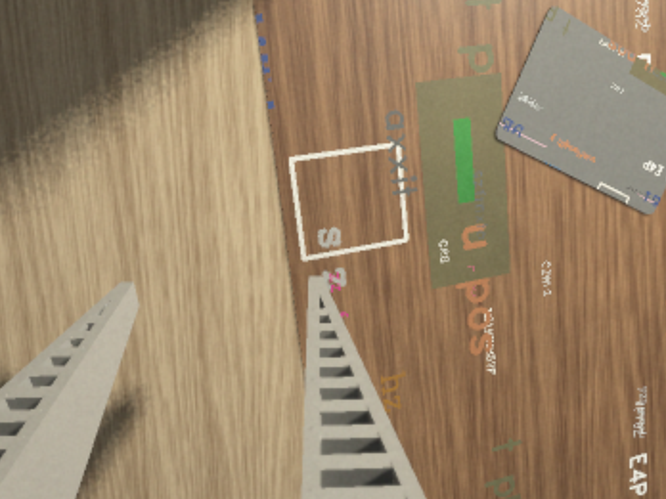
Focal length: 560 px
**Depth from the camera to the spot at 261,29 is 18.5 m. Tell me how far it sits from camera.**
Roughly 18.5 centimeters. The 18.5 m figure must have the wrong number or unit.

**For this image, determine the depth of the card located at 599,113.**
22.5 centimeters

